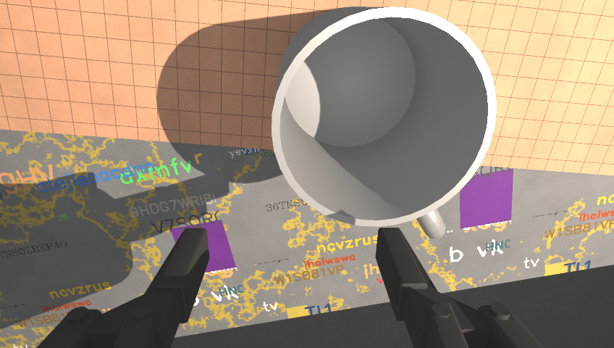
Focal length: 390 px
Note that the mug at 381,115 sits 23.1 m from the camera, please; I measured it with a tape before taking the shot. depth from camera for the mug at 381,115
I think there's been a mix-up: it looks like 23.1 centimeters, not 23.1 m.

